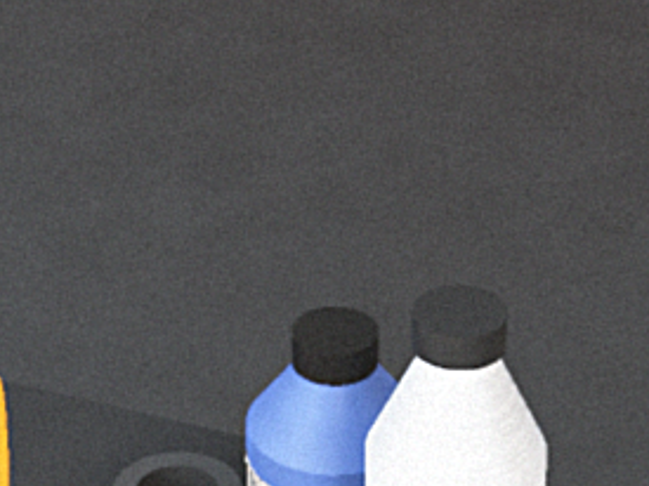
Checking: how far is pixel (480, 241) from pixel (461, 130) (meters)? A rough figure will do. Measured in 3D, the distance from pixel (480, 241) to pixel (461, 130) is 0.2m.
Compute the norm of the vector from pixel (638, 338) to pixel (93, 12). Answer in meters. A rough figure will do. Pixel (638, 338) and pixel (93, 12) are 0.8m apart.
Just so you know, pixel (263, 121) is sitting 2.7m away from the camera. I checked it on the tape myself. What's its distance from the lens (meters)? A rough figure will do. The depth of pixel (263, 121) is 2.7m.
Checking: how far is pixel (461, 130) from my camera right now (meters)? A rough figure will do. The camera is separated from pixel (461, 130) by 2.7m.
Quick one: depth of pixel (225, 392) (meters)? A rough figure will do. Pixel (225, 392) sits 2.3m from the camera.
